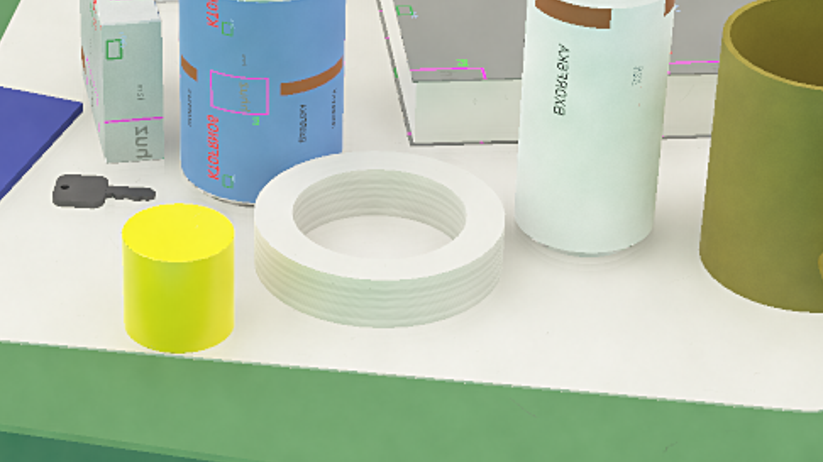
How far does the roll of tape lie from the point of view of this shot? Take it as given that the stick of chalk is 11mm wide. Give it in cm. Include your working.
Real span ≈ 10.6 cm
Edges: (254, 239), (503, 239)
Apparent span = 503 - 254 = 249 px
Focal length ≈ 2760 px
Depth = focal length * real span / apparent span = 2760 * 10.6 / 249 = 117.5 cm
